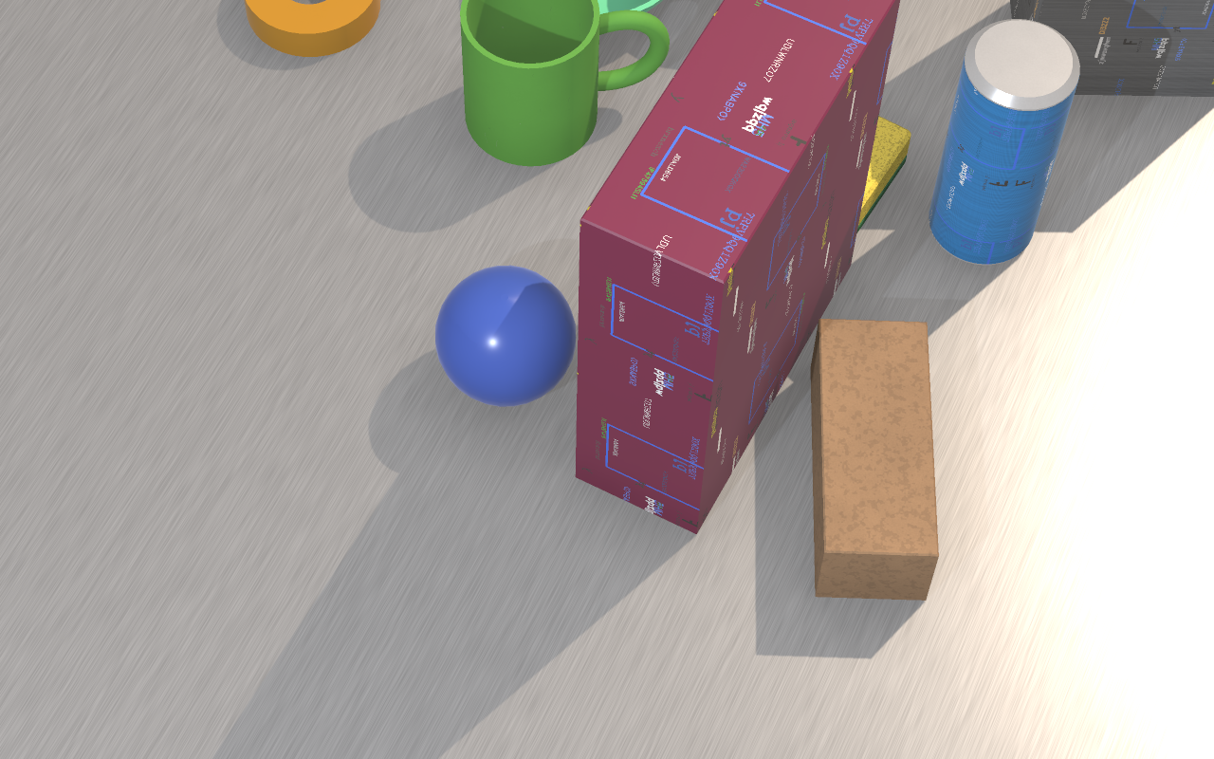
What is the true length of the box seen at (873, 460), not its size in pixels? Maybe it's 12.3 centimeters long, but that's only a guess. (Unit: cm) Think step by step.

Depth: about 113.5 cm
Edge pixels: (871, 321), (877, 598)
Size in pixels = sqrt((877 - 871)^2 + (598 - 321)^2) = 277 px
Focal length: about 2450 px
Actual size = depth * size in pixels / focal length = 113.5 * 277 / 2450 = 12.8 cm
